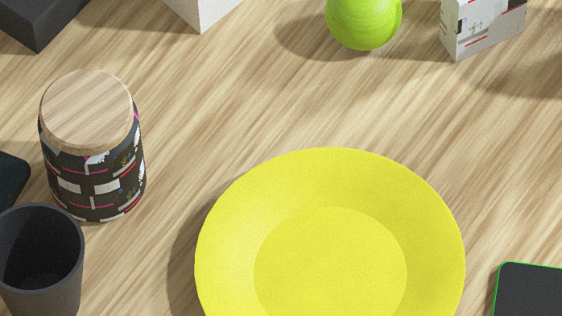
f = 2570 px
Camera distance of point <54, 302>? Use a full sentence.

The distance between the lens and point <54, 302> is 1.91 meters.

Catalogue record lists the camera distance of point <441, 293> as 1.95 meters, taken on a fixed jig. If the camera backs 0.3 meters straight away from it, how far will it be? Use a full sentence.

It works out to 2.25 meters.

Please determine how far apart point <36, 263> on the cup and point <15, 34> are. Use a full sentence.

Point <36, 263> on the cup and point <15, 34> are 0.21 meters apart.

